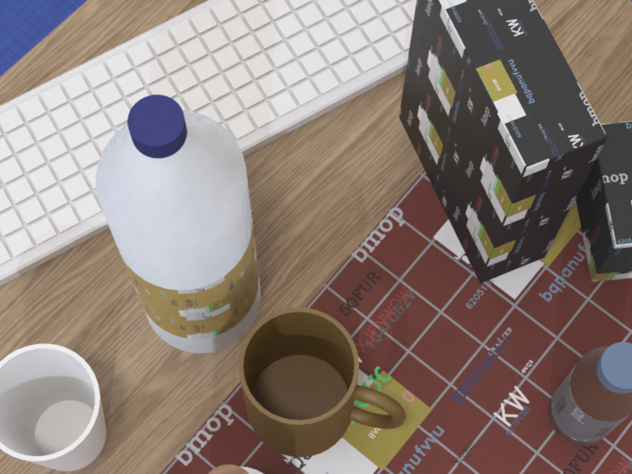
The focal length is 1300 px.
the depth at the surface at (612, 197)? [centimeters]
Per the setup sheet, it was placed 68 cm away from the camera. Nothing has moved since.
68 cm
